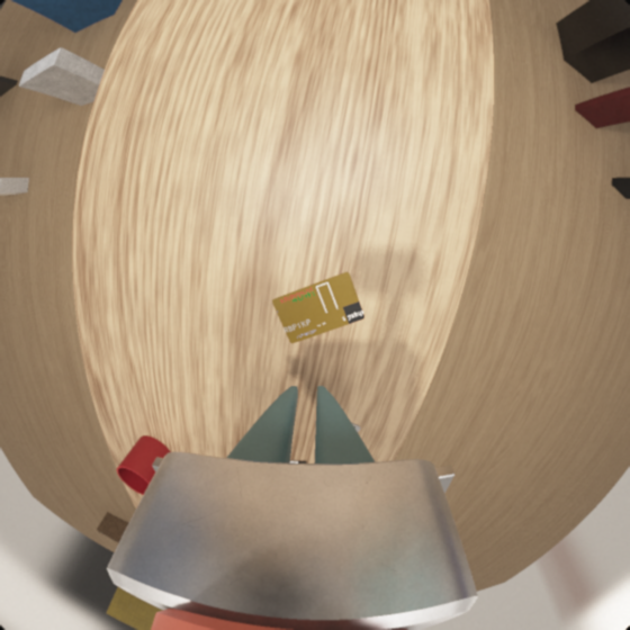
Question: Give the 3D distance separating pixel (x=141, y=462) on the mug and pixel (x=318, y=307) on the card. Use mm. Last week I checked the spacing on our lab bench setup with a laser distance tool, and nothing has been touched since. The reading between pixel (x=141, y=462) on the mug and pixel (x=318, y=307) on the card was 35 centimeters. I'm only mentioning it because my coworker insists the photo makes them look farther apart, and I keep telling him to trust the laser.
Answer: 350

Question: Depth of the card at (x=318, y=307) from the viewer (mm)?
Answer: 285

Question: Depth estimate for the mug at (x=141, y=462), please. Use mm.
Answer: 312

